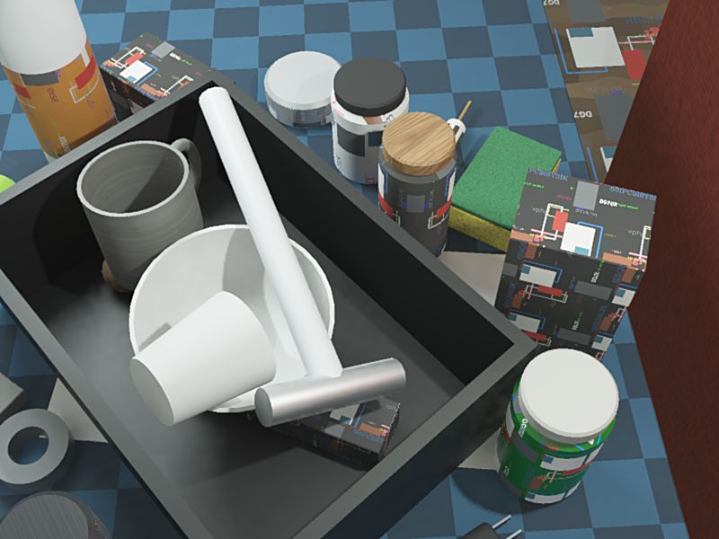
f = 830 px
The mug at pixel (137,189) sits 717 millimetres from the camera.
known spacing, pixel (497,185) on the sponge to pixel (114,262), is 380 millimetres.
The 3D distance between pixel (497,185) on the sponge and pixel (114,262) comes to 380 millimetres.
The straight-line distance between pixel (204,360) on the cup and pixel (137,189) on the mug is 253 millimetres.
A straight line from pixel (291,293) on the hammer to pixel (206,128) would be 261 millimetres long.
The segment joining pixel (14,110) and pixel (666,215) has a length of 893 millimetres.
